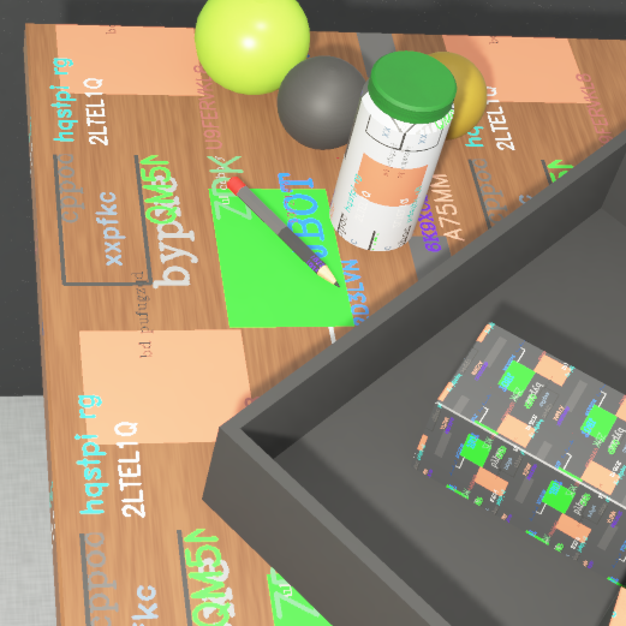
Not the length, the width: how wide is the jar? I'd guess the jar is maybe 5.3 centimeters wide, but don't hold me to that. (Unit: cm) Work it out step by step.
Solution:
Distance: about 109.5 cm
Edge pixels: (350, 136), (436, 165)
Size in pixels = sqrt((436 - 350)^2 + (165 - 136)^2) = 91 px
Focal length: about 1690 px
Real size = distance * size in pixels / focal length = 109.5 * 91 / 1690 = 5.9 cm
